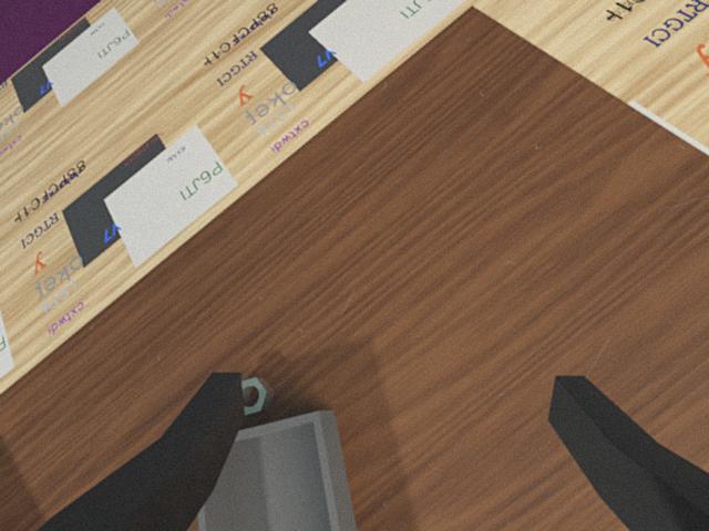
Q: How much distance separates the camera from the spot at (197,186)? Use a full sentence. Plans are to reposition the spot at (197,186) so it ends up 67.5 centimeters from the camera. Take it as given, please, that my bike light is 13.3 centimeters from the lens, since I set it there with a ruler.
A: In camera coordinates, the spot at (197,186) has a depth of 31.3 centimeters.
